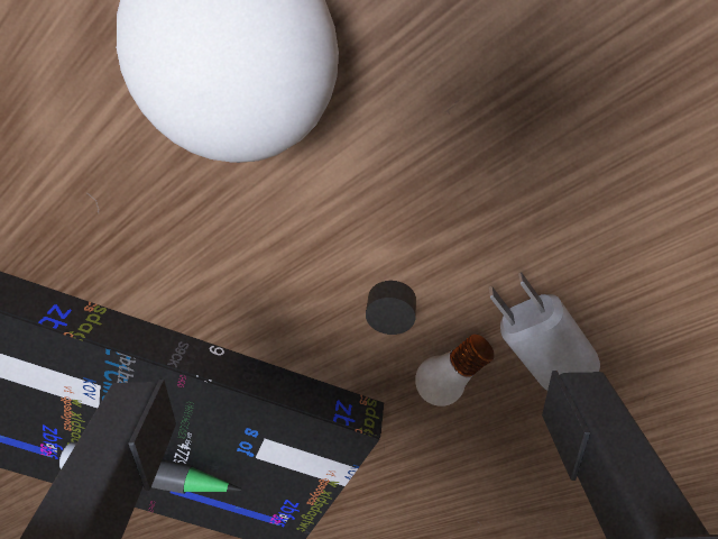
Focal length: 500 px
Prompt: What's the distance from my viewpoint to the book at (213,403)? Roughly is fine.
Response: Approx. 0.24 meters.

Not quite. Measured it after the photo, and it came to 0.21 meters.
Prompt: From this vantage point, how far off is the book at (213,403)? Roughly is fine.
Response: 0.21 meters.

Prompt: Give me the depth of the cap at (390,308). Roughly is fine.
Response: Approx. 0.18 meters.

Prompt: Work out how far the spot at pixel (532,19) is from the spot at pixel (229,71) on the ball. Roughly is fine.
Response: Approx. 0.08 meters.

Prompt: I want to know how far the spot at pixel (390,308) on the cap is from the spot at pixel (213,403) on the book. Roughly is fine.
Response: Approx. 0.09 meters.

